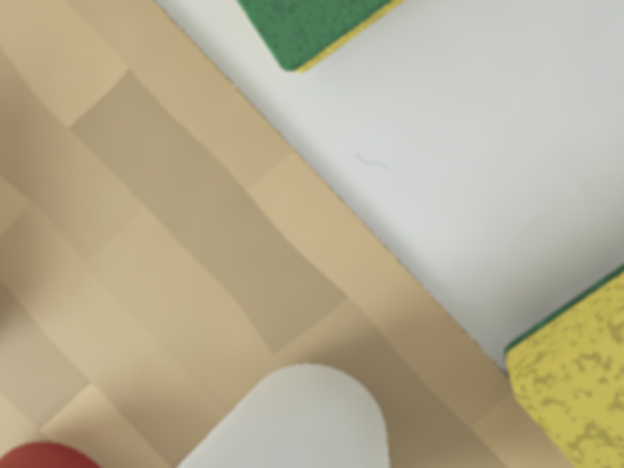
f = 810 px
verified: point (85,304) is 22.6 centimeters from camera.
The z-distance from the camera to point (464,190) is 20.9 centimeters.
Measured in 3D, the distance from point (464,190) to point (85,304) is 10.8 centimeters.
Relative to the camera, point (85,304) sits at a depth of 22.6 centimeters.
